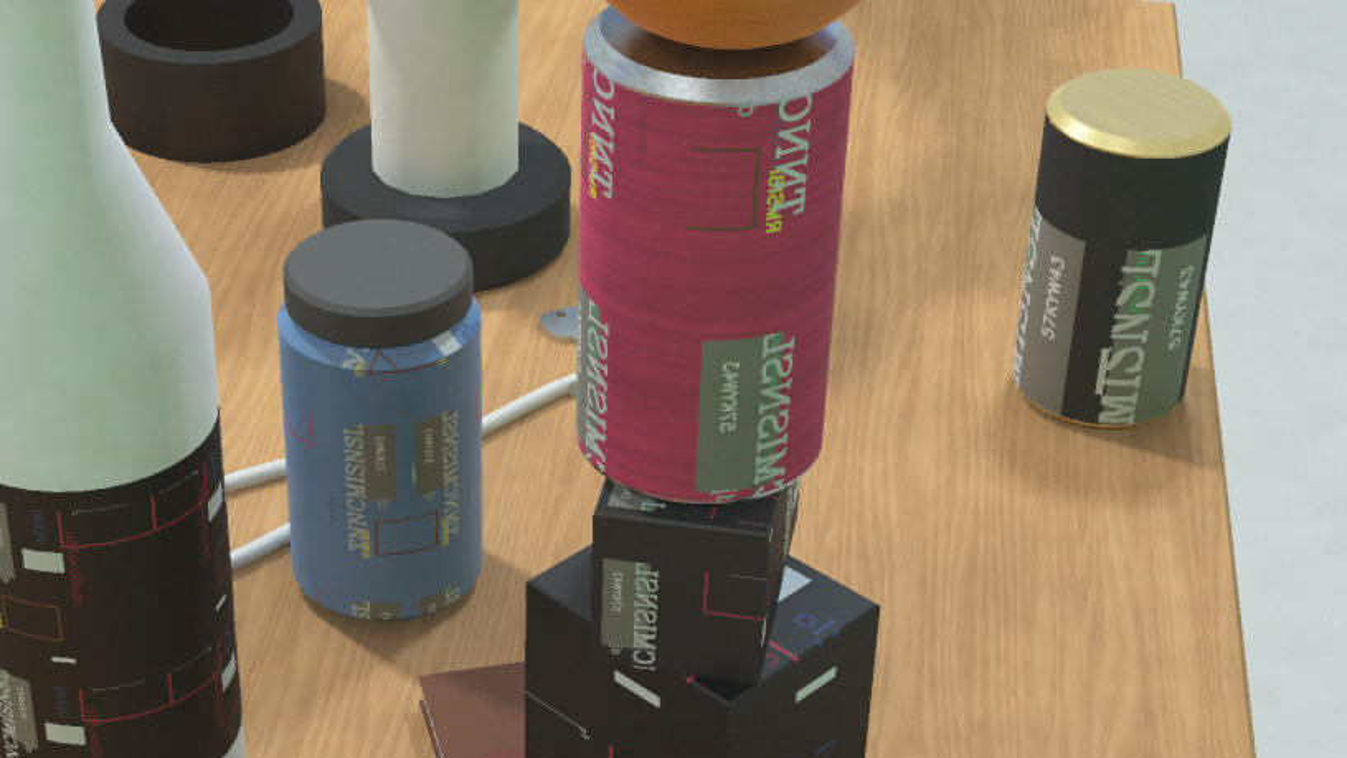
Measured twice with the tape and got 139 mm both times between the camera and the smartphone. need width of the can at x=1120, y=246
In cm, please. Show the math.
Depth ≈ 96.5 cm
Edge pixels: (1030, 233), (1206, 264)
Apparent size = √((1206 - 1030)² + (264 - 233)²) = 179 px
Focal length ≈ 2630 px
True size = depth × apparent size / focal length = 96.5 × 179 / 2630 = 6.6 cm
